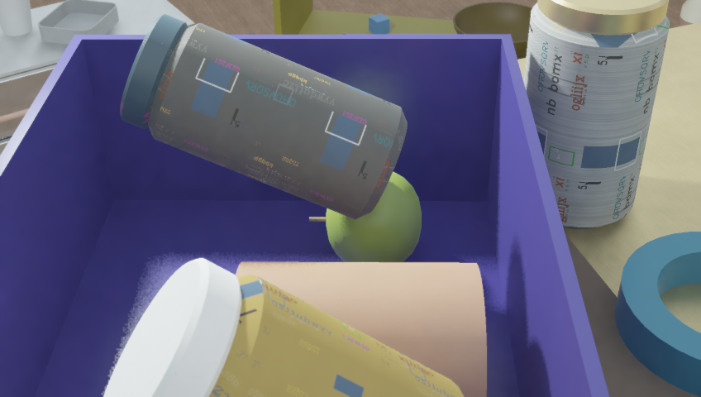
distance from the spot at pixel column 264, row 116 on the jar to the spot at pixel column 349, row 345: 182 millimetres.
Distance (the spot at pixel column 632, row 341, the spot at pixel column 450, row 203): 160 millimetres.
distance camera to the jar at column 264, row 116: 453 millimetres.
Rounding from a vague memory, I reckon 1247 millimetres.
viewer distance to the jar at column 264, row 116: 453 millimetres.
